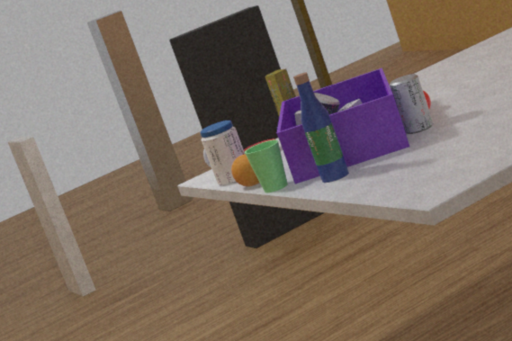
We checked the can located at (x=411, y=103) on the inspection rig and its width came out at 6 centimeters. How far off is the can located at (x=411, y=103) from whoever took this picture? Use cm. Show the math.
True span ≈ 6.0 cm (as stated)
Endpoints: (398, 108), (424, 99)
Span in the image = √((424 - 398)² + (108 - 99)²) = 28 px
Focal length ≈ 1040 px
Distance from the camera = focal length · true span / span in the image = 1040 · 6.0 / 28 = 222.9 cm
